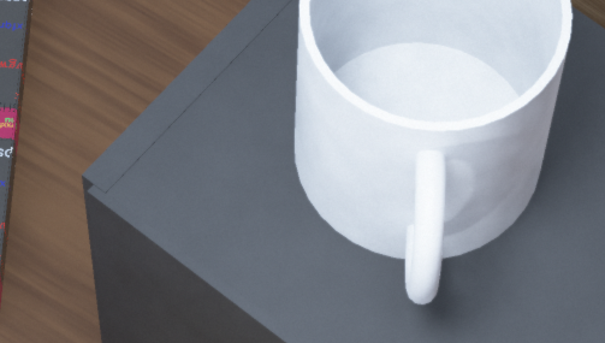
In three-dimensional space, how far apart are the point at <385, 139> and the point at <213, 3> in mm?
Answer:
508
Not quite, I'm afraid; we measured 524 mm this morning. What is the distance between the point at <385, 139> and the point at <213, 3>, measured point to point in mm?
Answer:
524
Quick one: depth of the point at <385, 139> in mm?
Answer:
877
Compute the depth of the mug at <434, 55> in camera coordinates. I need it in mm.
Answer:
988
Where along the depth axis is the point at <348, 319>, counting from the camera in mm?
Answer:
942
